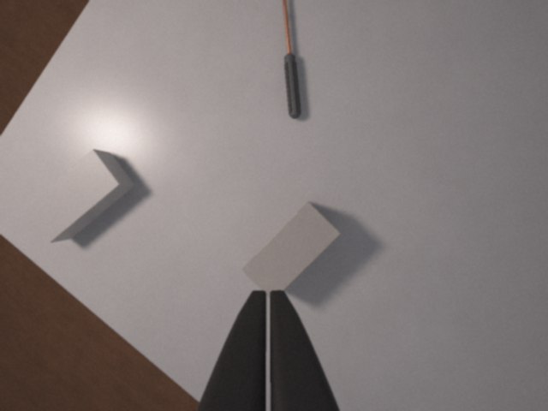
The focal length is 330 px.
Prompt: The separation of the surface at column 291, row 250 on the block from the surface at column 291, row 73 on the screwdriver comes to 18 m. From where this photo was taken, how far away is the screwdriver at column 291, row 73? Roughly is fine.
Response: Approximately 35 cm.

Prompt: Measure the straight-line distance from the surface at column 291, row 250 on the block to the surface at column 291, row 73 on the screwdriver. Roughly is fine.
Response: About 18 cm, going by the photo. Is 18 m a typo?

